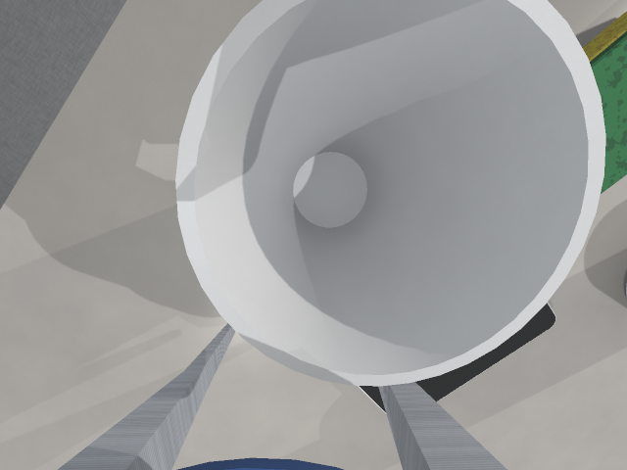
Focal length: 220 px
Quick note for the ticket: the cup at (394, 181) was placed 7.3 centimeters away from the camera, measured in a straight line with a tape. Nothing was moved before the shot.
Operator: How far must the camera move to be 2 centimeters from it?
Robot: 5.3 centimeters
